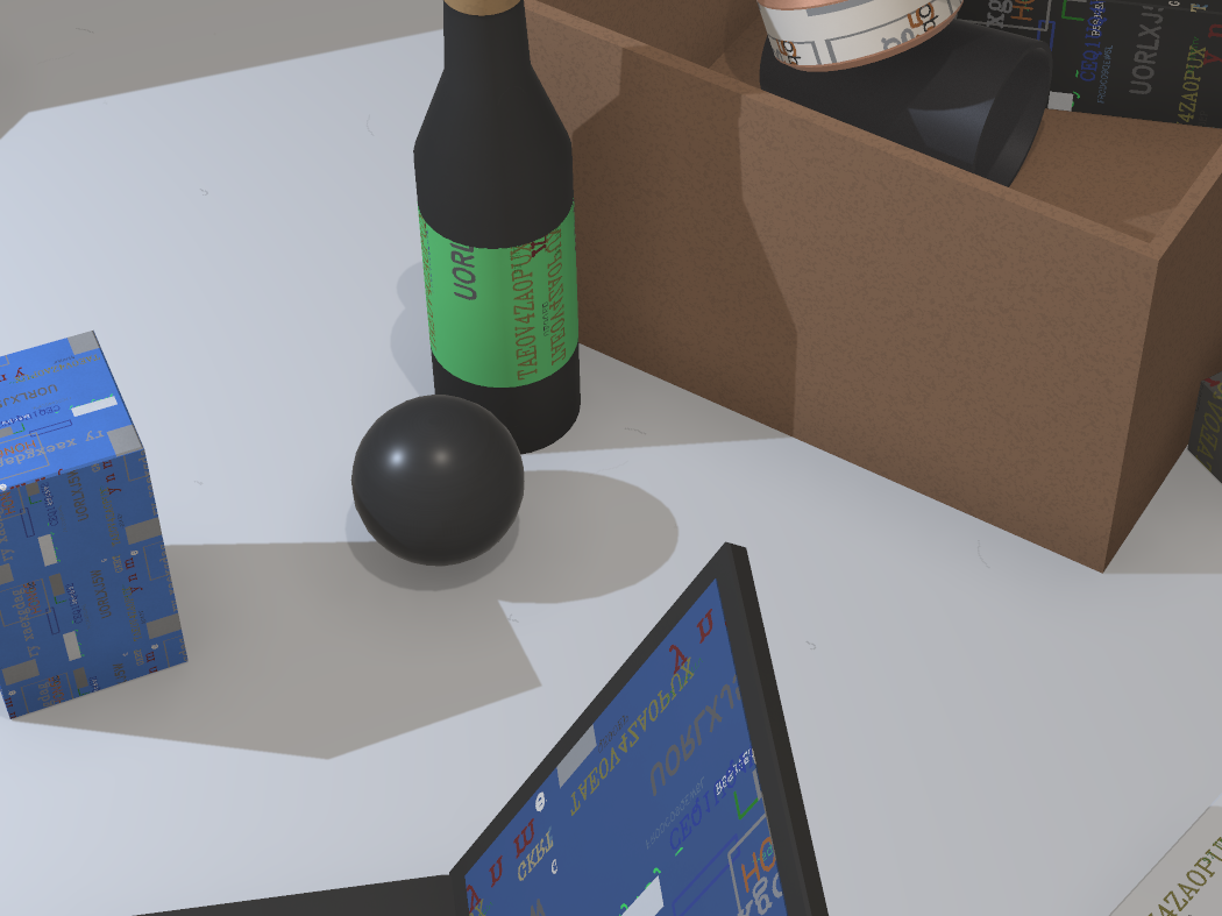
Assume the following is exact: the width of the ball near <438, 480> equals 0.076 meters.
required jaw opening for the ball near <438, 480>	0.076 meters
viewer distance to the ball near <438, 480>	1.199 meters
